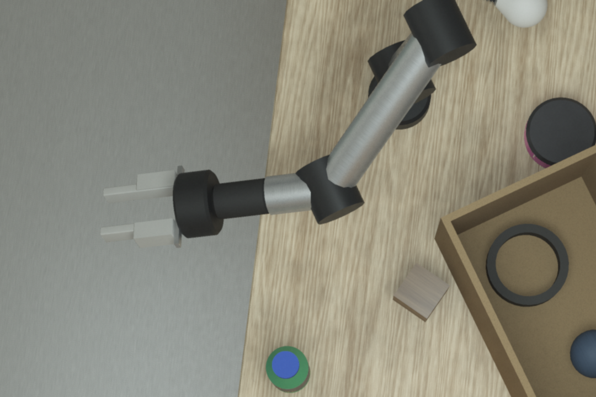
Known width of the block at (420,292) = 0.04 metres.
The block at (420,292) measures 0.04 metres across.
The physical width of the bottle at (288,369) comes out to 0.04 metres.
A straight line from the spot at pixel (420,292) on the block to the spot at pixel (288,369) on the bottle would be 0.17 metres long.
